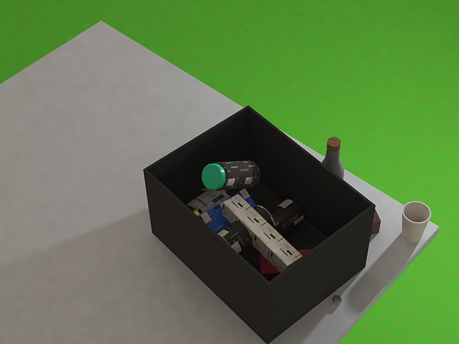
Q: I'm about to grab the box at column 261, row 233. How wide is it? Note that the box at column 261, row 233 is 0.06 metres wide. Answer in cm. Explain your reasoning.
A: Physical size = 6.0 cm (from the question)
So the width is 6.0 cm.
